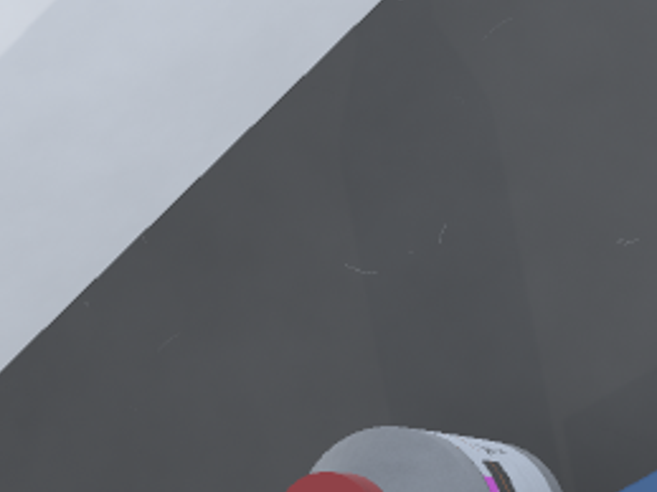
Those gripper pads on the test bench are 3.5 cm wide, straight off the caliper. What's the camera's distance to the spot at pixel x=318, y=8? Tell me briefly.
Depth: 103.9 cm.

